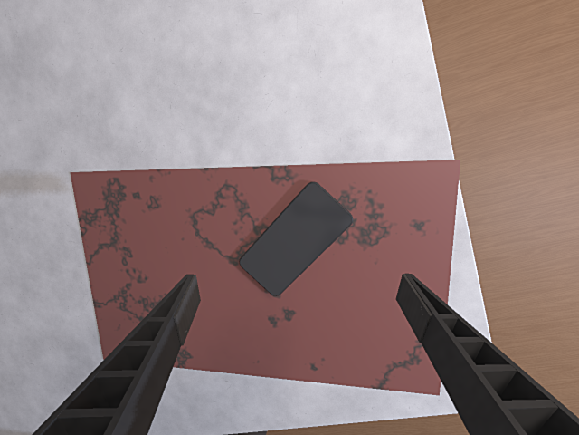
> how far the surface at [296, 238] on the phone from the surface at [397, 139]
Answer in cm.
15.8
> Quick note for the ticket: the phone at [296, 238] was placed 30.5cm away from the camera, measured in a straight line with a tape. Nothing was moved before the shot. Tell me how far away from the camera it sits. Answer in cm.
30.5
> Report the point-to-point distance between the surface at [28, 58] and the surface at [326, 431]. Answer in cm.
143.7
